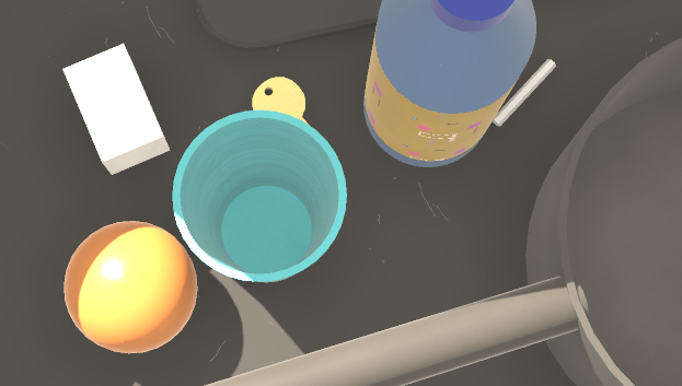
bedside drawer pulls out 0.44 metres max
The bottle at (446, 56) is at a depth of 0.479 metres.
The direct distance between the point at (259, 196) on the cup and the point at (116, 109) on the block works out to 0.075 metres.
